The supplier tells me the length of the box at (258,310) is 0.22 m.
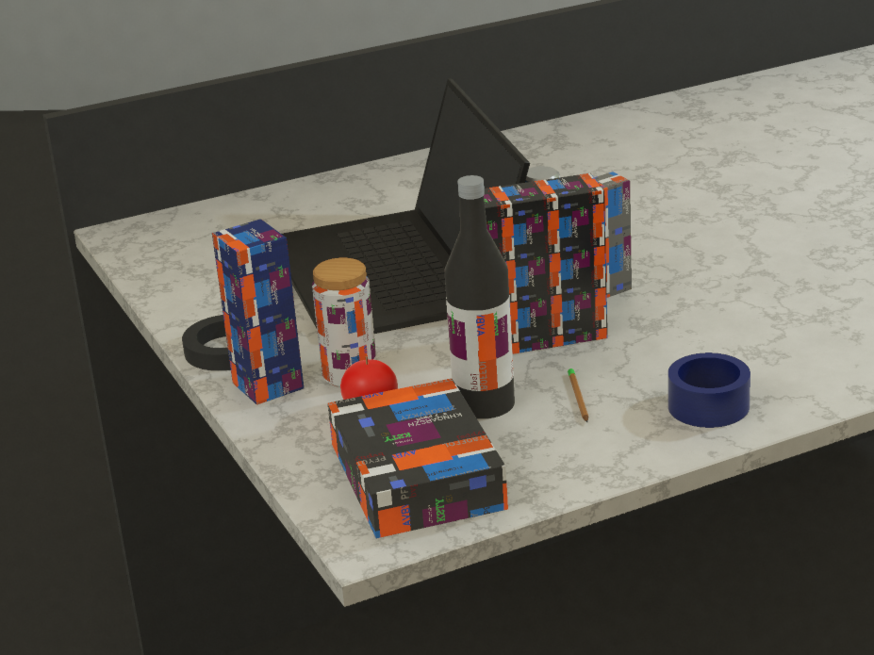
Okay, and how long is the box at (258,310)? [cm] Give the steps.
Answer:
Physical size = 22.0 cm (as stated)
So the length is 22.0 cm.
